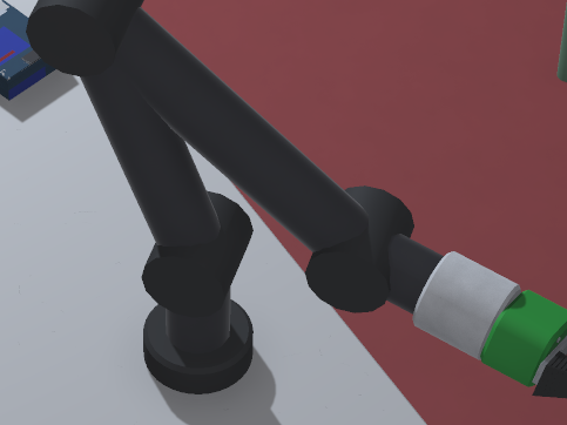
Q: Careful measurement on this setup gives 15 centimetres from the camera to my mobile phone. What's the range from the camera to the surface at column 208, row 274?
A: Looks like 224 centimetres.
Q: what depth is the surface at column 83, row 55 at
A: 209 centimetres.
